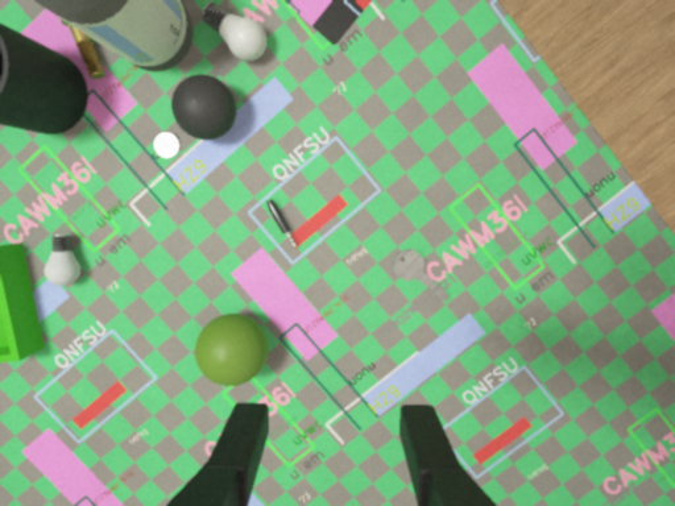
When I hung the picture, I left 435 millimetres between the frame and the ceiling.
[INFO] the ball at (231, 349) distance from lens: 320 millimetres
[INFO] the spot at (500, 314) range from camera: 370 millimetres
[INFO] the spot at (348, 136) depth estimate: 353 millimetres
